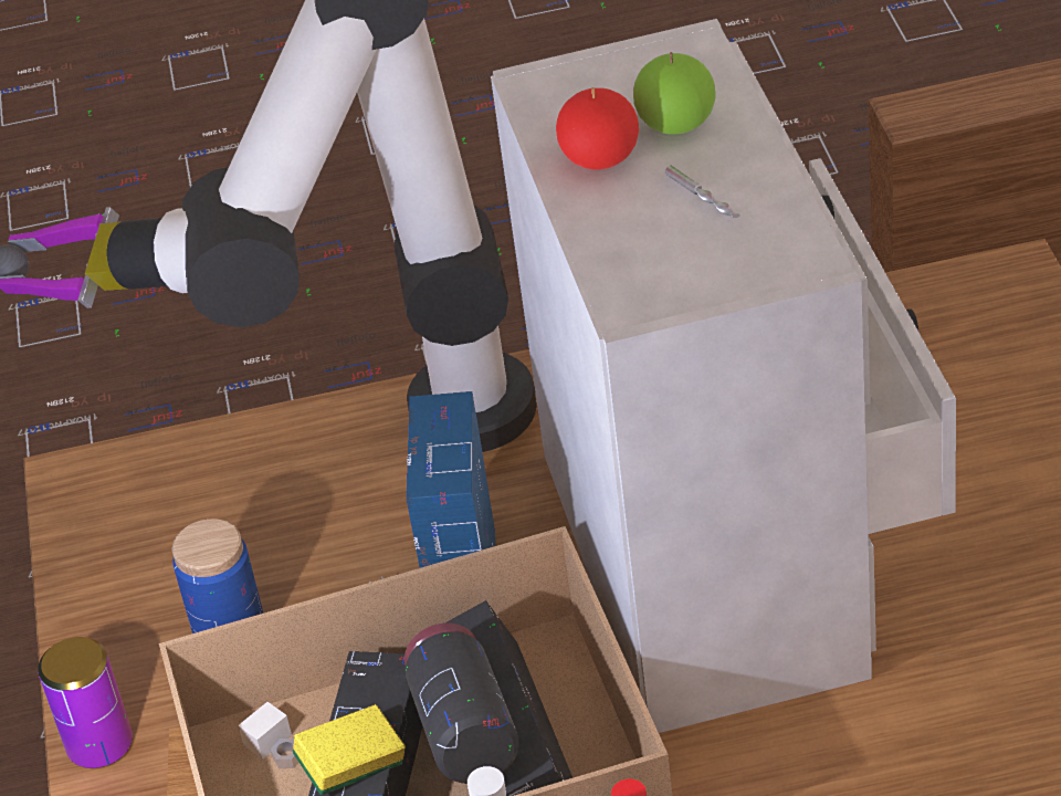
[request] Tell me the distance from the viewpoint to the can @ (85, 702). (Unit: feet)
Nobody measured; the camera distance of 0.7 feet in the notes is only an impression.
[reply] 7.9
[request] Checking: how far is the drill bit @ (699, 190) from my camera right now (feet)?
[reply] 7.2
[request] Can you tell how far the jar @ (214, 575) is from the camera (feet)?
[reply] 8.1
